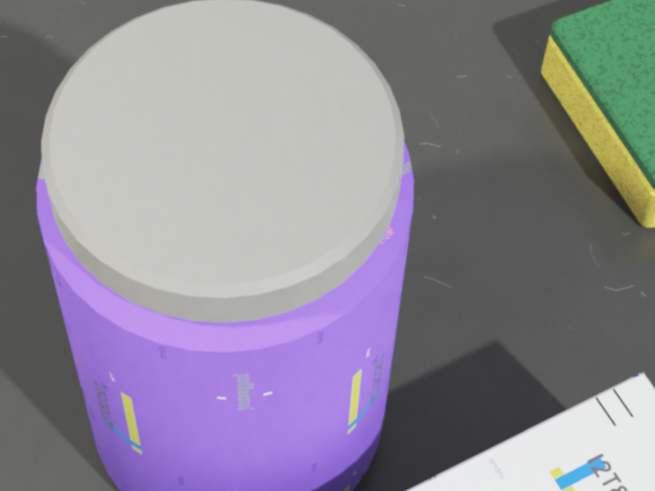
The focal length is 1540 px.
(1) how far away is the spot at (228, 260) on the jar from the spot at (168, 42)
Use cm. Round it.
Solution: 6
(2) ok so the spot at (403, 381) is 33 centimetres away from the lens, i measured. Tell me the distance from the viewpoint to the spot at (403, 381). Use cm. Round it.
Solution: 33
